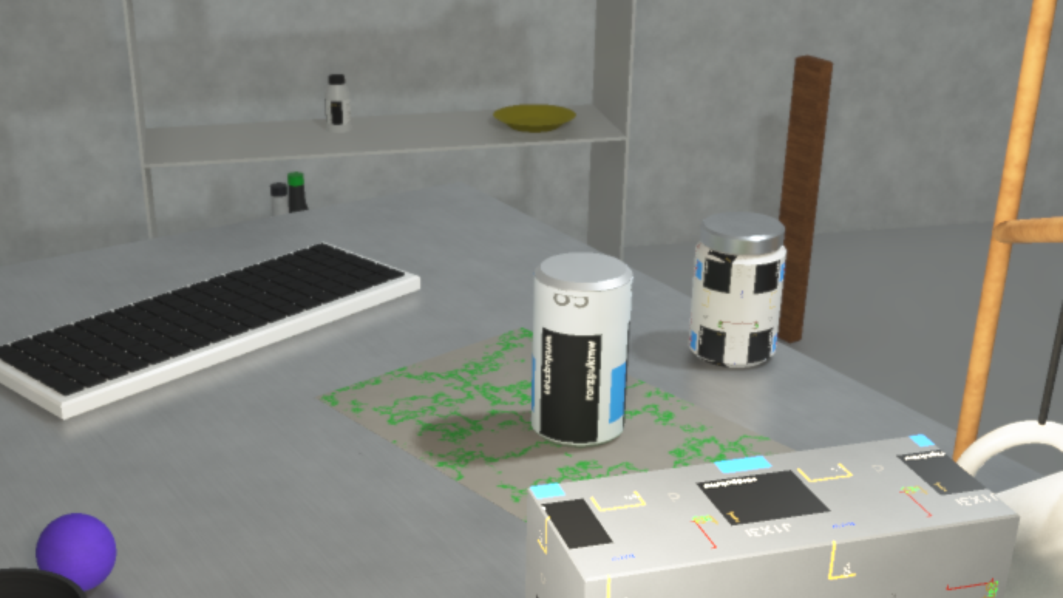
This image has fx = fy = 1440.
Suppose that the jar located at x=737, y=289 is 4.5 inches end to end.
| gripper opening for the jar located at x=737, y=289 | 2.5 inches. |
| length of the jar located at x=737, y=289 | 4.5 inches. |
